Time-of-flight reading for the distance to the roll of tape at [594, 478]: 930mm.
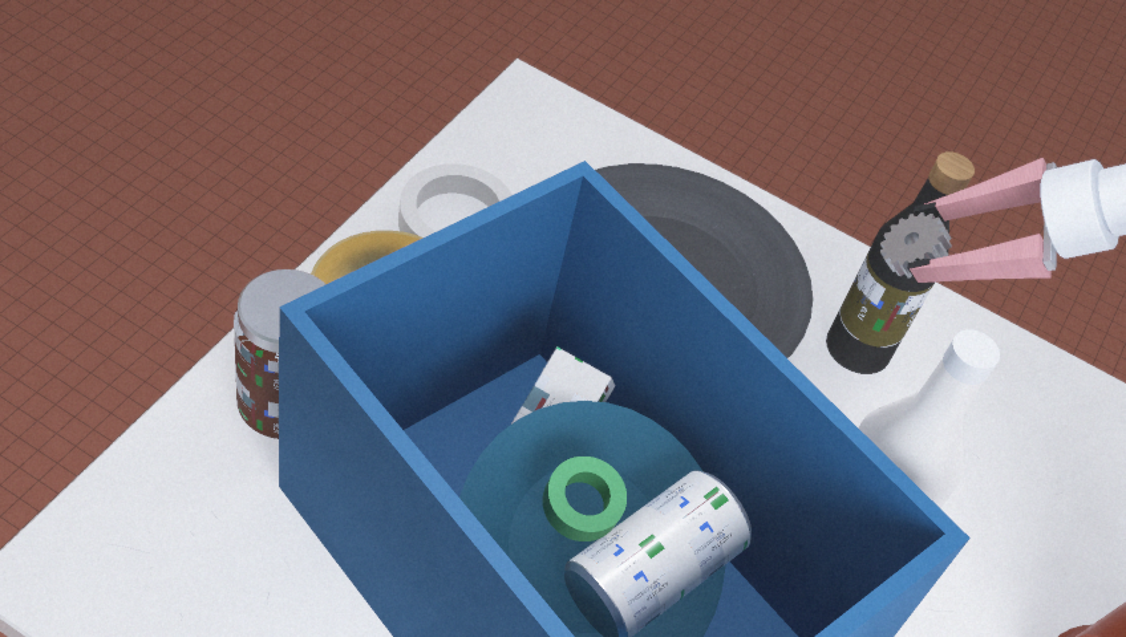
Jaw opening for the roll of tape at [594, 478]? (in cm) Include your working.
Depth ≈ 93.0 cm (from the question)
Opposite edges: (551, 477), (618, 521)
Apparent size = √((618 - 551)² + (521 - 477)²) = 80 px
Focal length ≈ 1400 px
Real size = depth · apparent size / focal length = 93.0 · 80 / 1400 = 5.3 cm
